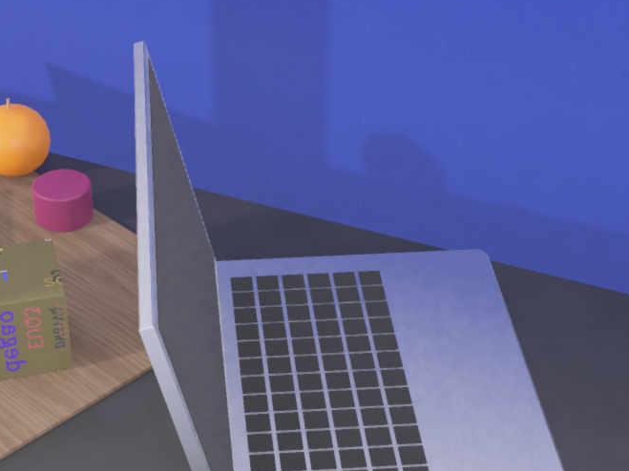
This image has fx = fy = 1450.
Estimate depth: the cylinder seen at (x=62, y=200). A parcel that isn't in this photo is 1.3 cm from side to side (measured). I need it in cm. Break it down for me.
True size ~ 4.6 cm
Endpoints: (33, 204), (92, 197)
Size in the image = sqrt((92 - 33)**2 + (204 - 197)**2) = 59 px
Depth = focal length * true size / size in the image = 1450 * 4.6 / 59 = 113.1 cm
